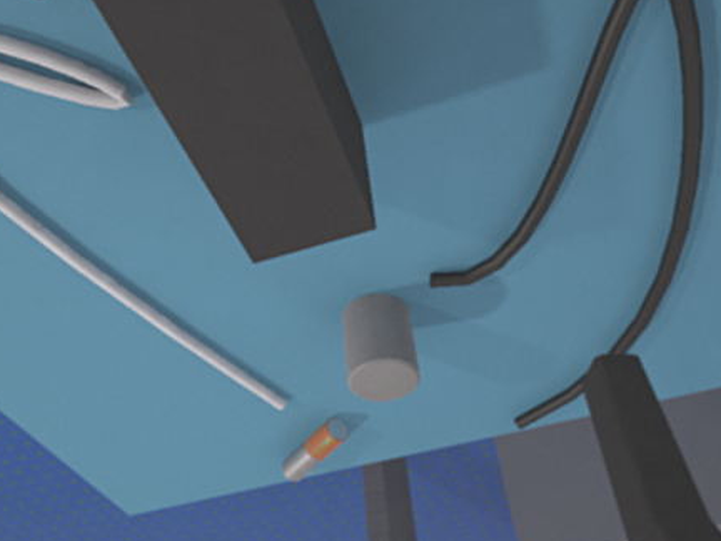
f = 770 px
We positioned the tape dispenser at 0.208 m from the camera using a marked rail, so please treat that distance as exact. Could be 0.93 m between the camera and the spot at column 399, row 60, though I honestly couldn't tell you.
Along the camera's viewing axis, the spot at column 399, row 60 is 0.263 m out.
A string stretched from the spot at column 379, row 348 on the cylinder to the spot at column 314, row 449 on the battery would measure 0.119 m.
